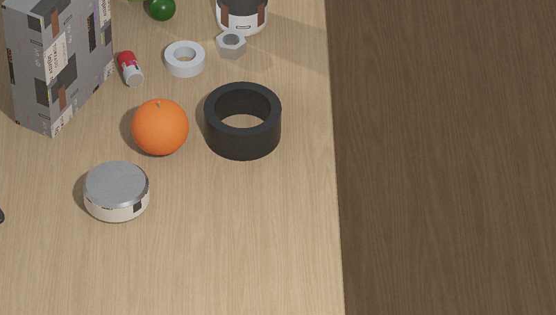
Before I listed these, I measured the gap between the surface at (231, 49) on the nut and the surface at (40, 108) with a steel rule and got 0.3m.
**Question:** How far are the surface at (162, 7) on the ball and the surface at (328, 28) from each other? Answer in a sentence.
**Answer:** The vector from the surface at (162, 7) on the ball to the surface at (328, 28) has a length of 1.08m.

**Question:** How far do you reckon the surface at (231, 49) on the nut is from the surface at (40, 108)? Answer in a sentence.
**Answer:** Going straight from the surface at (231, 49) on the nut to the surface at (40, 108) covers 0.3m.

